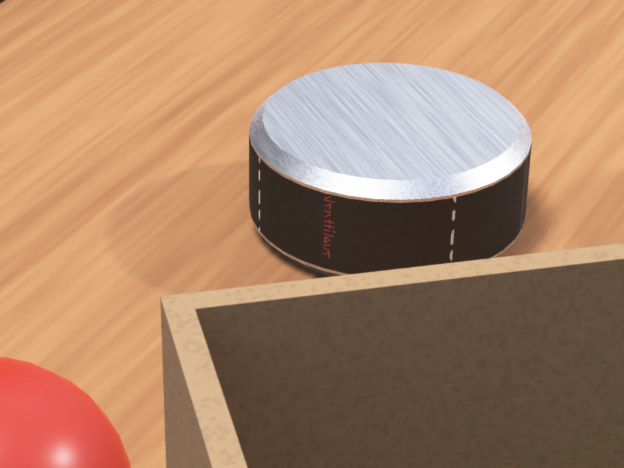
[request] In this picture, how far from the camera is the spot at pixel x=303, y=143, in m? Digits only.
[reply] 0.524
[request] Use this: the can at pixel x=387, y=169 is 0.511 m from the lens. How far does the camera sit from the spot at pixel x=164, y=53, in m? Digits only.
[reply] 0.657
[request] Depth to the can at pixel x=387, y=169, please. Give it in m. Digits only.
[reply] 0.511
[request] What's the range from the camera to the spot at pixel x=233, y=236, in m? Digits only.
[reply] 0.546
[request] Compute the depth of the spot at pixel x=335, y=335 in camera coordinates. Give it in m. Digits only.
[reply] 0.302
